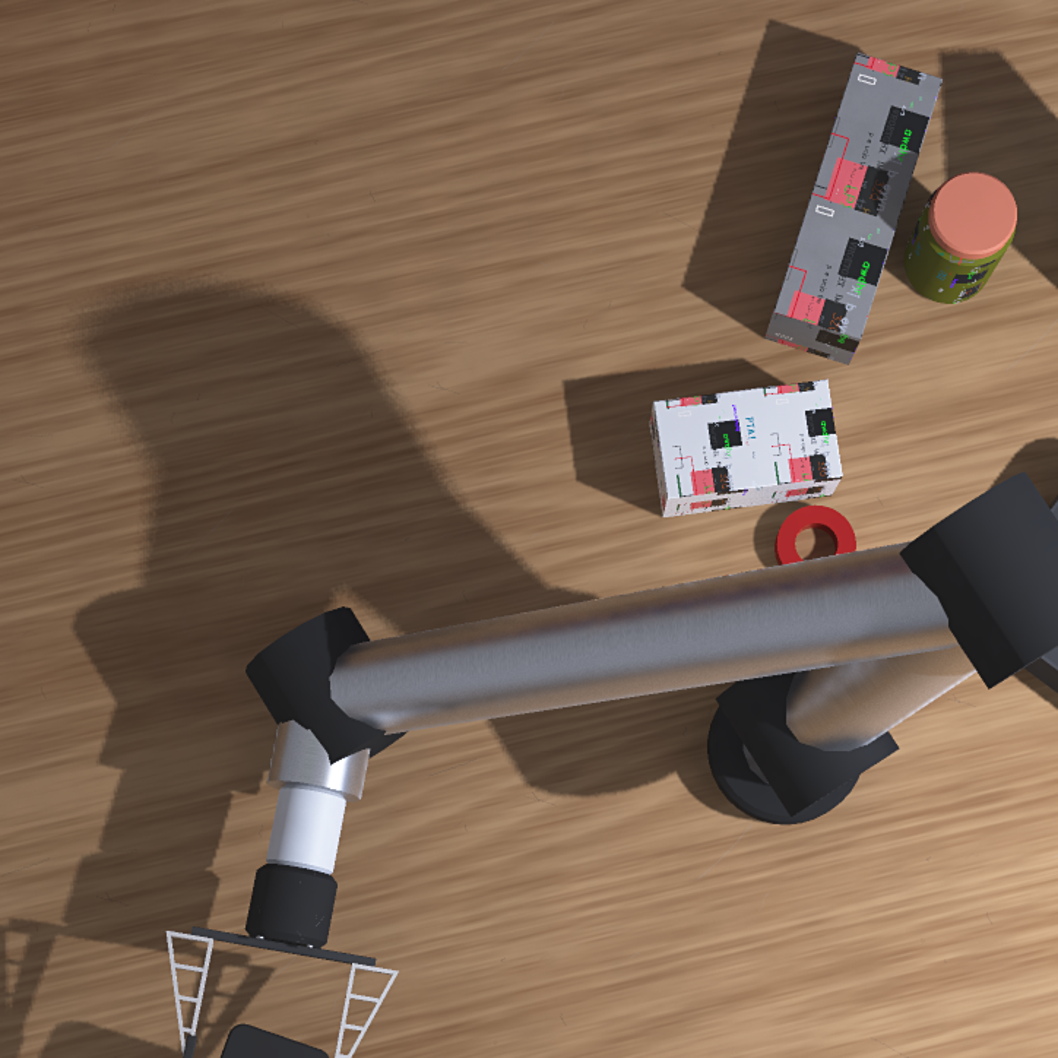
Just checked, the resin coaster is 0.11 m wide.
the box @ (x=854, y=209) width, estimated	0.07 m
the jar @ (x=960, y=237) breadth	0.07 m
